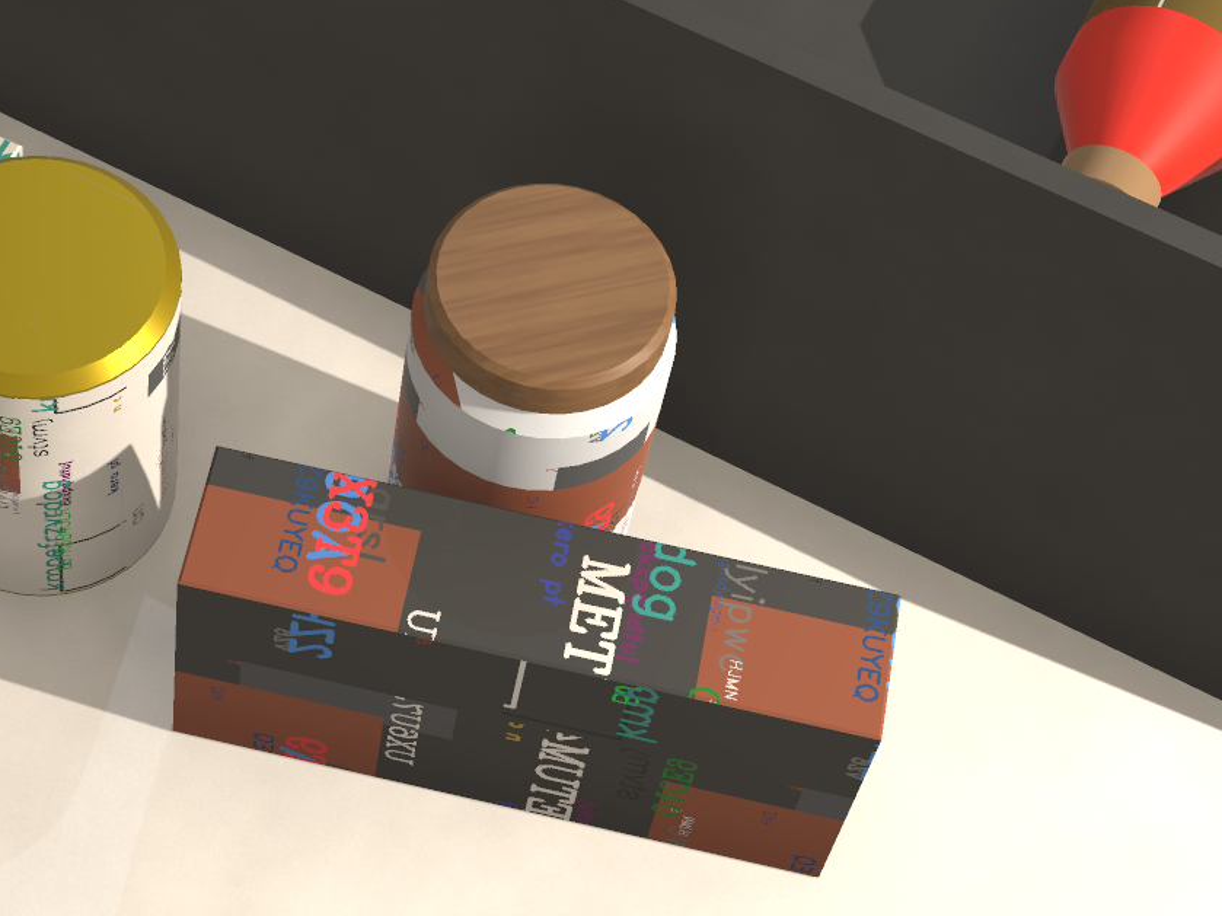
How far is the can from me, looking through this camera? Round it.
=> roughly 0.77 metres
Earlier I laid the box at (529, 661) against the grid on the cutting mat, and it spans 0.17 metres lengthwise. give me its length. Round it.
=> 0.17 metres
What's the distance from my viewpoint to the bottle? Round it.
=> roughly 0.89 metres
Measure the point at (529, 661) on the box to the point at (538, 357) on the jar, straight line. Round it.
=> roughly 0.07 metres
